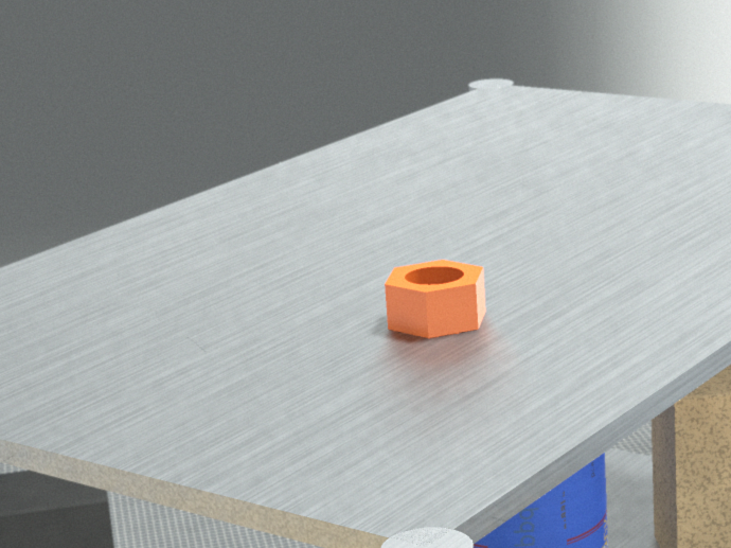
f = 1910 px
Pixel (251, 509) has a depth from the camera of 17 inches.
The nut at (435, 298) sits 21 inches from the camera.
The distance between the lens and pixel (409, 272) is 21 inches.
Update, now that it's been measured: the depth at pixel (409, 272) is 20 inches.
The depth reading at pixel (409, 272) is 20 inches.
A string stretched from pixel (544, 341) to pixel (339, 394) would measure 2 inches.
